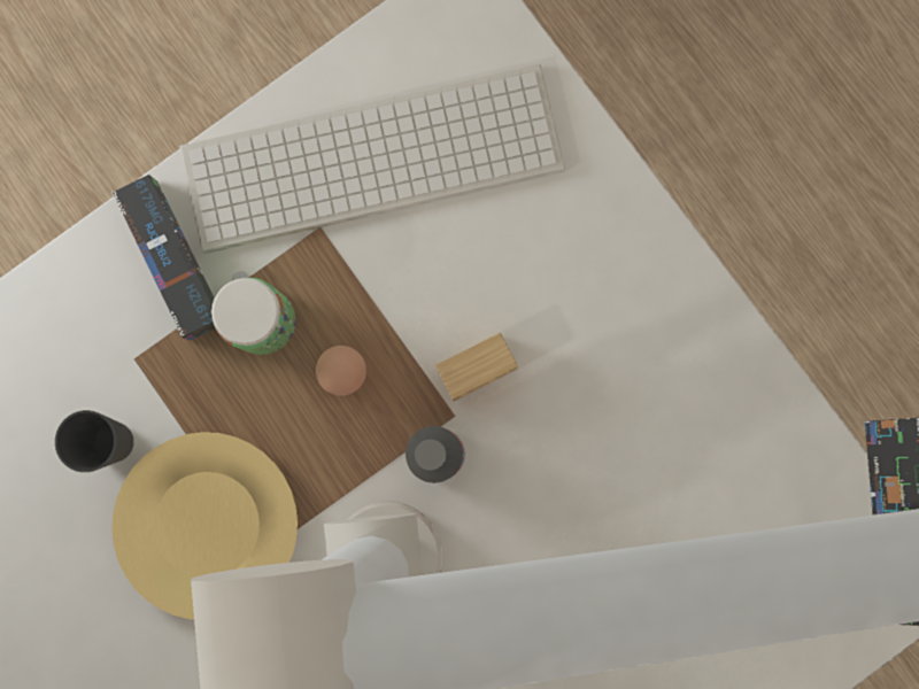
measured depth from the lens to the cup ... 5 feet
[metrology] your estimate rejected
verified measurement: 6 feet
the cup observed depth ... 6 feet
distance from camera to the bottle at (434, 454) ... 5 feet
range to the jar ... 6 feet
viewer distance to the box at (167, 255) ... 6 feet
